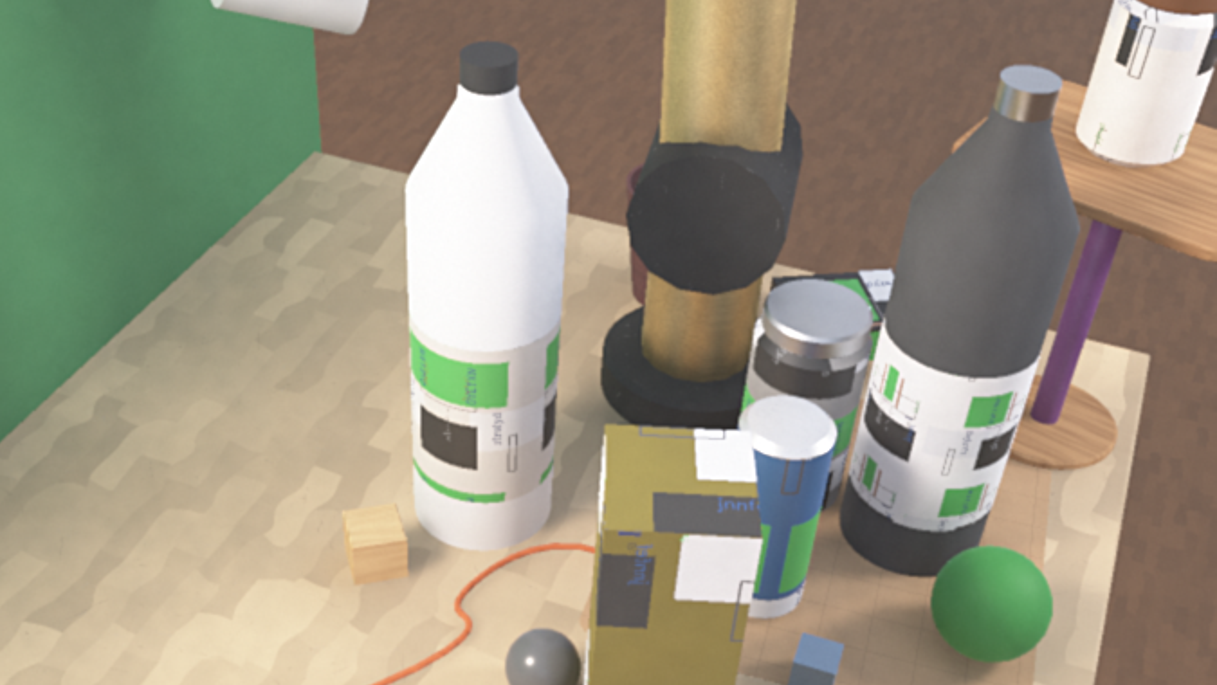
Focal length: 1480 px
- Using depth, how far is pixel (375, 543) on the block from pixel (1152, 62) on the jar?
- 52.1 cm.
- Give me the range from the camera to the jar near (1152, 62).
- 83.2 cm.
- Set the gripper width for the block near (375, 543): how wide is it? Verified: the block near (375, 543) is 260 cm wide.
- It looks closer to 3.5 cm, so I'd double-check that 260 cm.
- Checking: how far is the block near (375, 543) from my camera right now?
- 87.8 cm.
